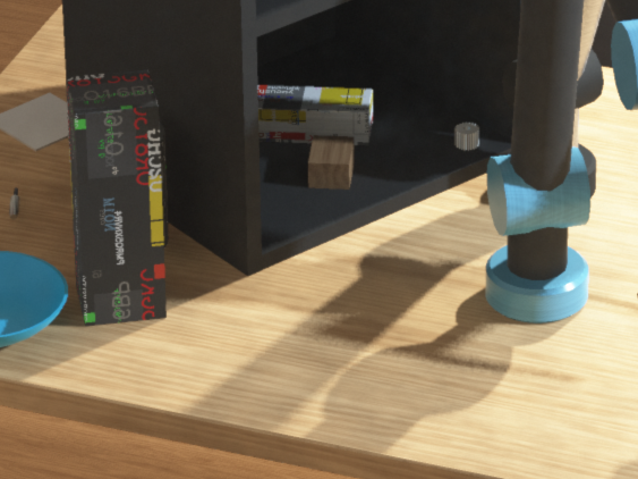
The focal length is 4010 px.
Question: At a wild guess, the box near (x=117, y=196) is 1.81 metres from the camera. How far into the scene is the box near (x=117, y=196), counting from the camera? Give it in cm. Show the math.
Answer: True size ≈ 22.6 cm
Edge pixels: (111, 73), (123, 322)
Apparent size = √((123 - 111)² + (322 - 73)²) = 249 px
Distance from the camera = focal length × true size / apparent size = 4010 × 22.6 / 249 = 364.0 cm
